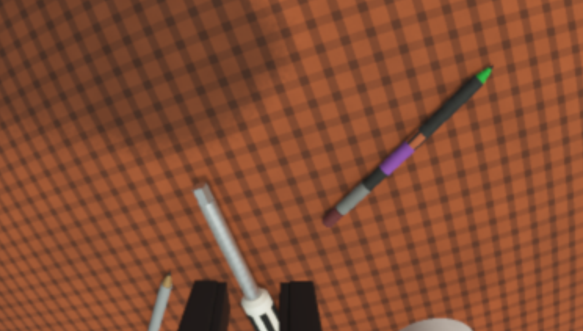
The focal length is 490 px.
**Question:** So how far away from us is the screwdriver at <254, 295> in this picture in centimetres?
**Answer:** 29cm

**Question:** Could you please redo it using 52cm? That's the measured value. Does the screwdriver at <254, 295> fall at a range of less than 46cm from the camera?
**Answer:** no

